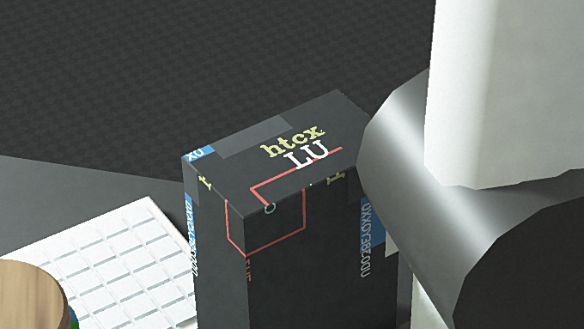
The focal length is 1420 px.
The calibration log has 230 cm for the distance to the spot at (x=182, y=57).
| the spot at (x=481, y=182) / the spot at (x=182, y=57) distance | 176.2 cm |
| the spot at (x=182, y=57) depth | 230 cm |
